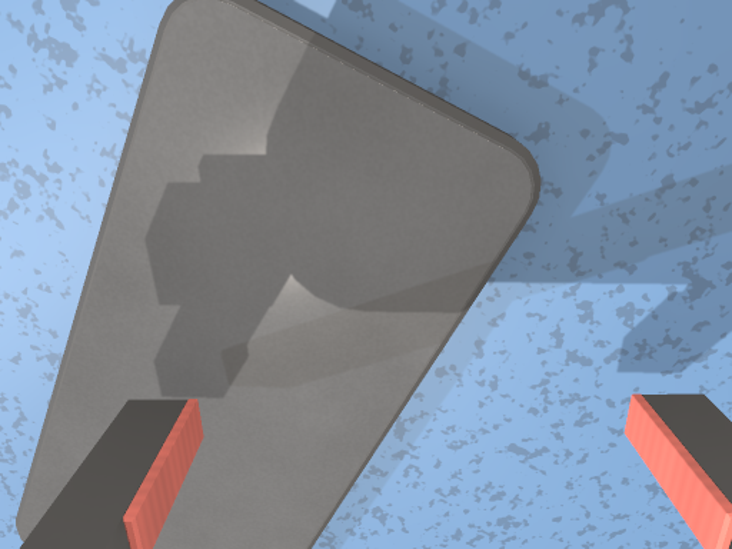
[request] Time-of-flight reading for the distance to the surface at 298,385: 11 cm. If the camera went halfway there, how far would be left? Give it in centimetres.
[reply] 5.5 cm
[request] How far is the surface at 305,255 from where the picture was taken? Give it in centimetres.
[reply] 9.8 cm
